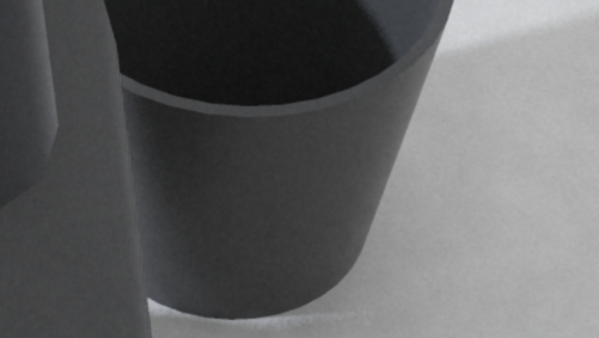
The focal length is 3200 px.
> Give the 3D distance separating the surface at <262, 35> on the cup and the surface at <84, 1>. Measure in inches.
roughly 5.9 in
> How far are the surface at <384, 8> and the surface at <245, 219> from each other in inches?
roughly 2.6 in
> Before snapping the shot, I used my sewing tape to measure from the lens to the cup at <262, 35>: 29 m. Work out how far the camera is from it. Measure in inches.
29 m can't be right. It looks like about 29.4 in.
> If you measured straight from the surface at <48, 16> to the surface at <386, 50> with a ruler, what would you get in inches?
roughly 6.1 in
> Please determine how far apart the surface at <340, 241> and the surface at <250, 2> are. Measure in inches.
roughly 2.6 in
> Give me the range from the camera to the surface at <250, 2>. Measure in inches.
roughly 29.2 in
